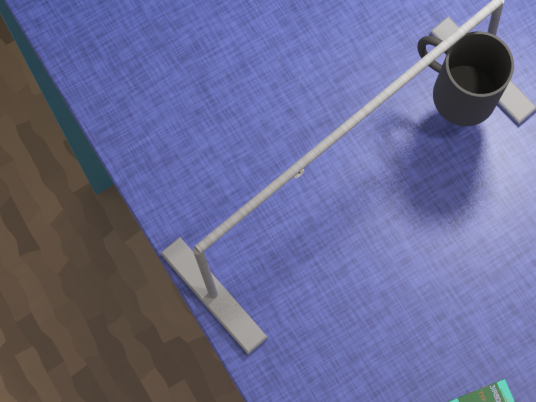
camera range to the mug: 5.8 ft
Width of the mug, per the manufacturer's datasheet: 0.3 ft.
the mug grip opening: 0.3 ft
